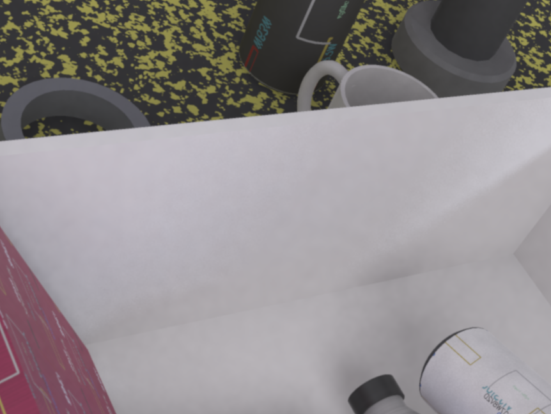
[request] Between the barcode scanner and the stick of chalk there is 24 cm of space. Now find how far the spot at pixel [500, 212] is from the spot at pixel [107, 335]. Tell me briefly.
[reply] About 28.2 cm, straight-line.
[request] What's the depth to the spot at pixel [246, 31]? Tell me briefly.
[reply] Roughly 82.5 cm.
